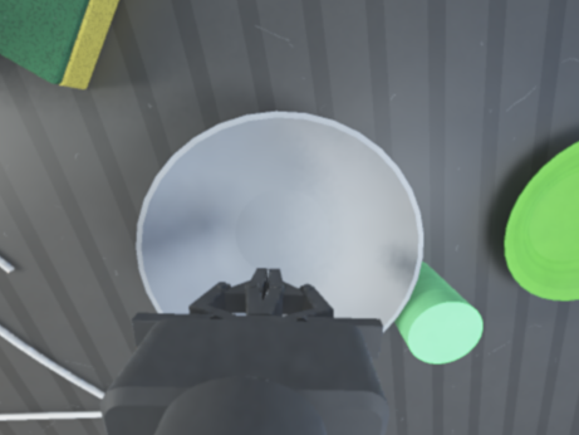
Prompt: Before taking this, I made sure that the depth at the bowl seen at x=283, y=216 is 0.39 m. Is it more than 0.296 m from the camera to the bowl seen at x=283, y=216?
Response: yep

